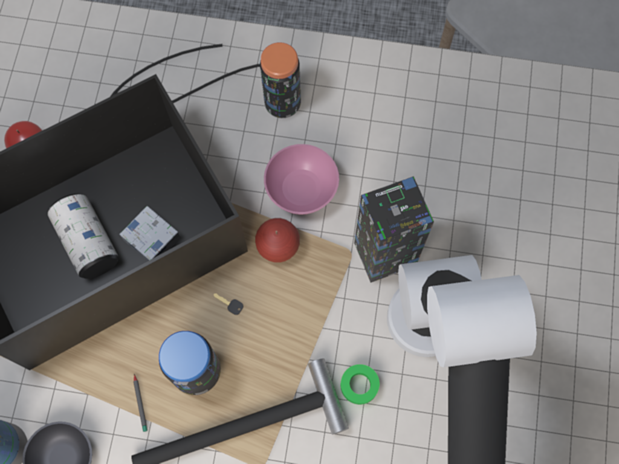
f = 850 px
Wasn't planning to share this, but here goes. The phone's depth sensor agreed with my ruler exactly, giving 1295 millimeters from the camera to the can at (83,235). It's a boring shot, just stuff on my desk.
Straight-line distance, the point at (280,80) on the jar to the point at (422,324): 441 millimeters.
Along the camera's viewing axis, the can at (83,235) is 1295 millimeters out.
